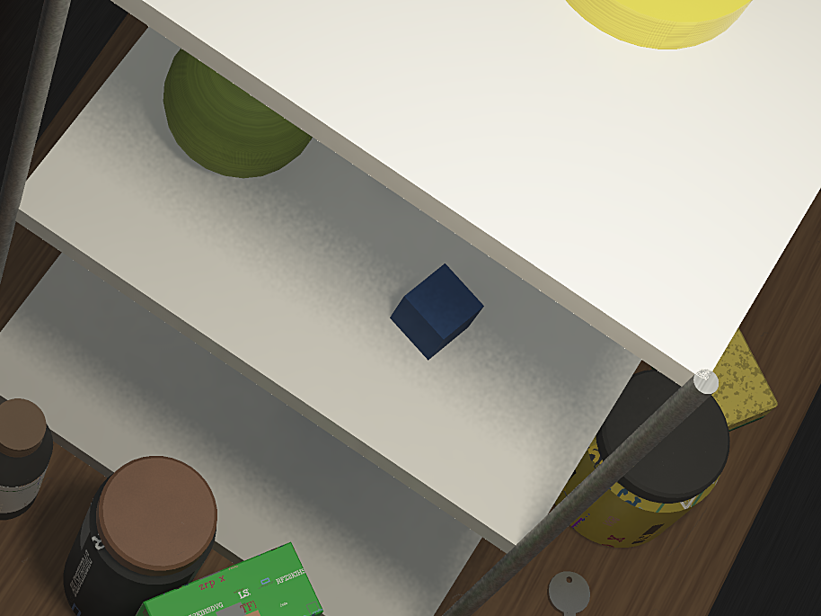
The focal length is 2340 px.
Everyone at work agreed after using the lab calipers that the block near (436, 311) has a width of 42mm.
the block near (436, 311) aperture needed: 42mm
